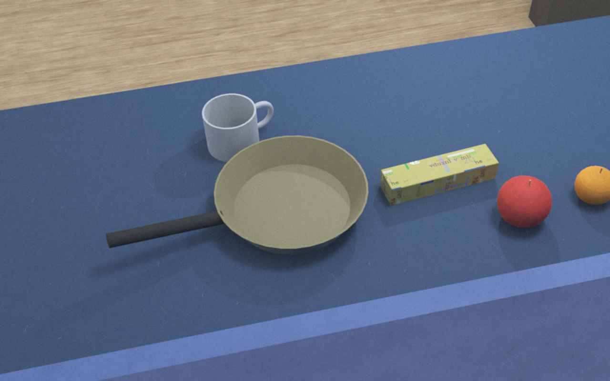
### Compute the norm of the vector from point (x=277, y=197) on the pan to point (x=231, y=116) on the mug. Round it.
about 19 centimeters

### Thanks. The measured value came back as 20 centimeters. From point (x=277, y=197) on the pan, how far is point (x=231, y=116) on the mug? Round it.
20 centimeters

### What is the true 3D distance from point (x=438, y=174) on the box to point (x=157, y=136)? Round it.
about 51 centimeters

